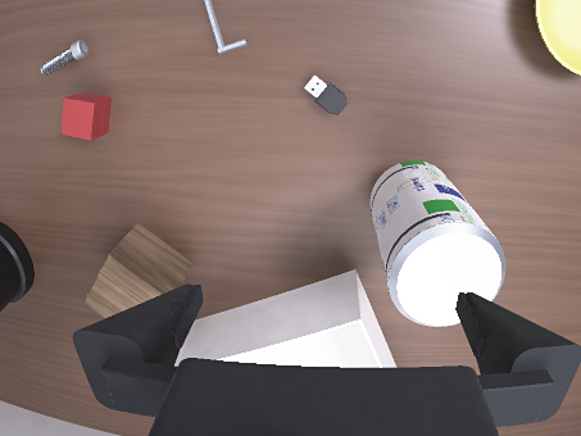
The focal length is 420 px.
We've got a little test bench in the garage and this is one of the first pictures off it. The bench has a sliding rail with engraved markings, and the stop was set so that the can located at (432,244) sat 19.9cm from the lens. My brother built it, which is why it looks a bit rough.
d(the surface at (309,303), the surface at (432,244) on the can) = 15.2cm
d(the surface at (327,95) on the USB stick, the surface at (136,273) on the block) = 19.1cm
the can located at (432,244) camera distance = 19.9cm
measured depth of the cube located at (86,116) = 28.4cm
